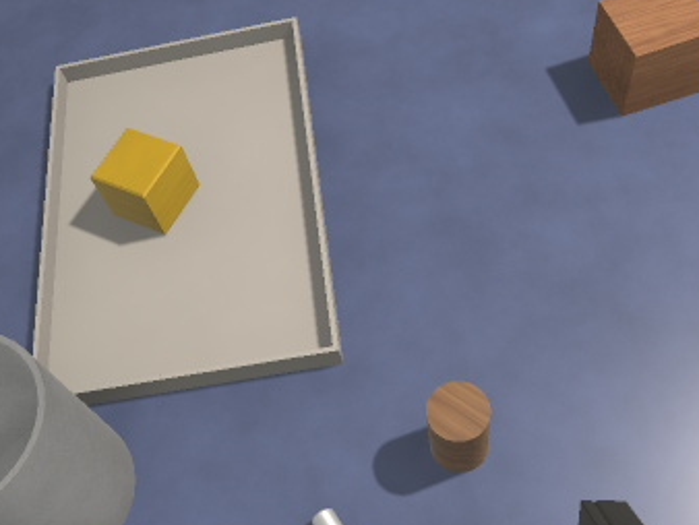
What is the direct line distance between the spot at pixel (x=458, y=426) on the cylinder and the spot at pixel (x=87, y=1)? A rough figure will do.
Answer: ~45 cm.
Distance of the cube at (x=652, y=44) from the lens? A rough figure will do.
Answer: ~47 cm.
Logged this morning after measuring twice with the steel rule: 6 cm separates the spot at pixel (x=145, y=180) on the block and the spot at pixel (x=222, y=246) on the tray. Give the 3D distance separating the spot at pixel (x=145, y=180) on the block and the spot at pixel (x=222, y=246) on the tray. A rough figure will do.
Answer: 6 cm.
